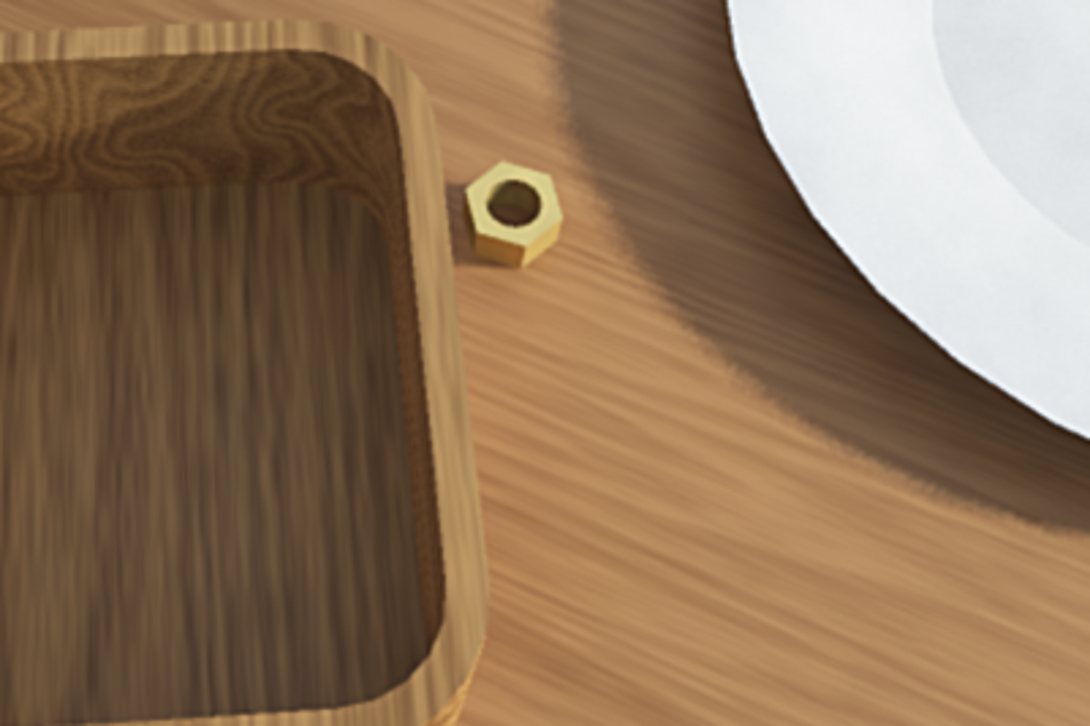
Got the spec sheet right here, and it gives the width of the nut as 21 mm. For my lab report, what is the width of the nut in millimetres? 21
